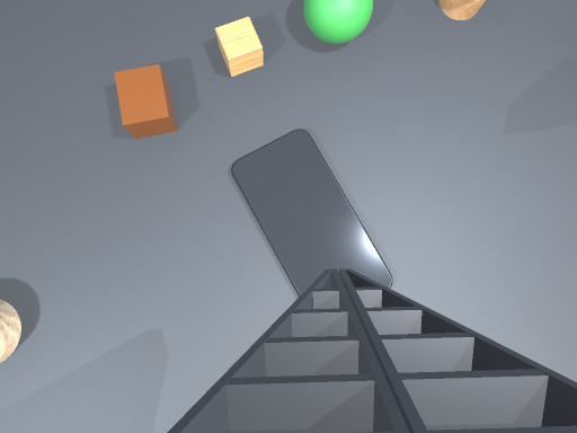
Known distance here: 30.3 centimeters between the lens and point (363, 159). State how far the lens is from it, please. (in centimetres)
30.3 centimeters
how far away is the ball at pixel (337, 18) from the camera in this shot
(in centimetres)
27.6 centimeters
